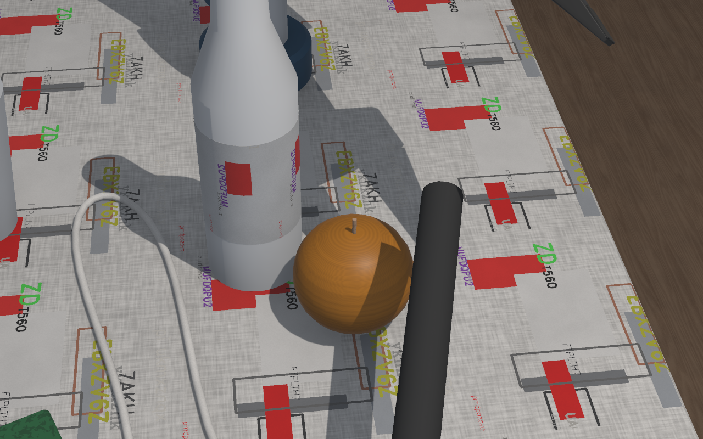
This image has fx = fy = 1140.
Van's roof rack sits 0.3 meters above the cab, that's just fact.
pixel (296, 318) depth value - 0.69 meters
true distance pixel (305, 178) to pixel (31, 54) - 0.27 meters
